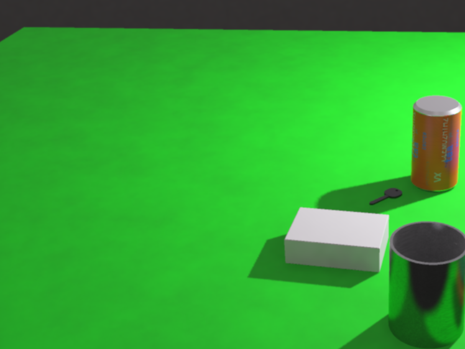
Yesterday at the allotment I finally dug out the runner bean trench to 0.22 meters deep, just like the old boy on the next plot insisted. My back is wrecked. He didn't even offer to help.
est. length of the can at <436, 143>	0.132 meters
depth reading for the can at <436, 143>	1.016 meters
